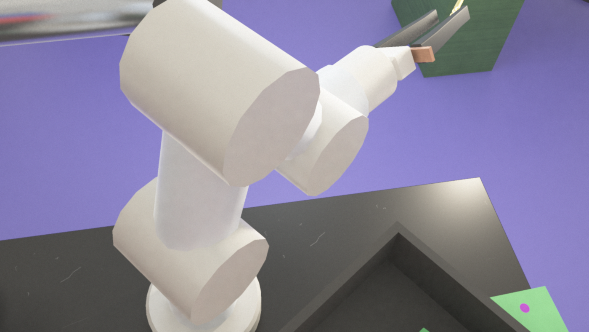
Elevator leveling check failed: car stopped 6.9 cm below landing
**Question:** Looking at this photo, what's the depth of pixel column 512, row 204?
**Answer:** 151.6 cm.

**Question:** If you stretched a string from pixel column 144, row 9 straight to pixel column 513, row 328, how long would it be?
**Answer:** 49.6 cm.

